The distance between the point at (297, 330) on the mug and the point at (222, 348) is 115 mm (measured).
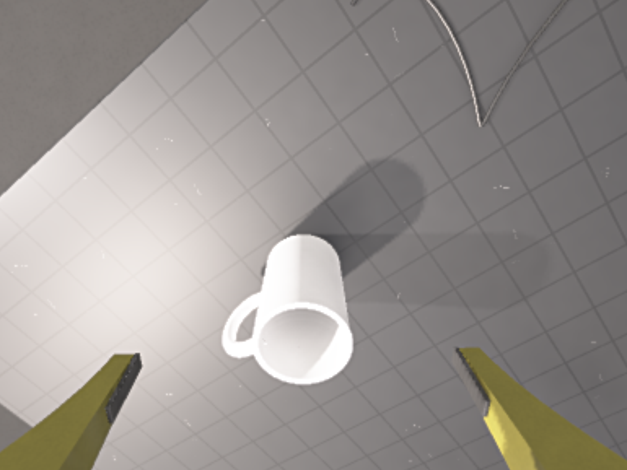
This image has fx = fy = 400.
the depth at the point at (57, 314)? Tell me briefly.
Depth: 380 mm.

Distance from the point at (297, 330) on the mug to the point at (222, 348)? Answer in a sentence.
It comes to 115 mm.

